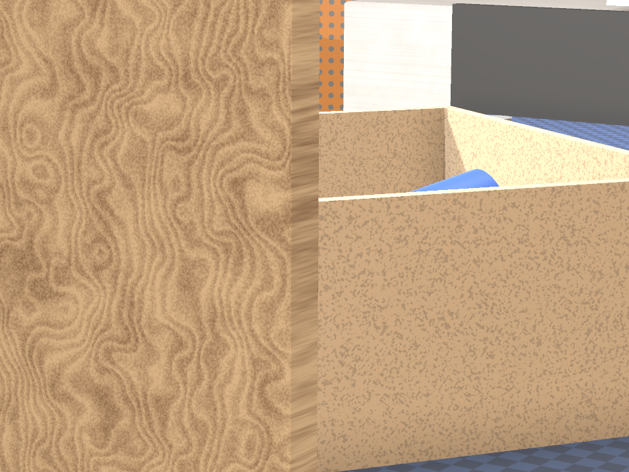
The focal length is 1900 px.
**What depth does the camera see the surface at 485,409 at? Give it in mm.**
1206mm

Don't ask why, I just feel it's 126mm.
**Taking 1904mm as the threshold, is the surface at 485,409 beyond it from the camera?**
no

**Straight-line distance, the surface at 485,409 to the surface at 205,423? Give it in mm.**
417mm

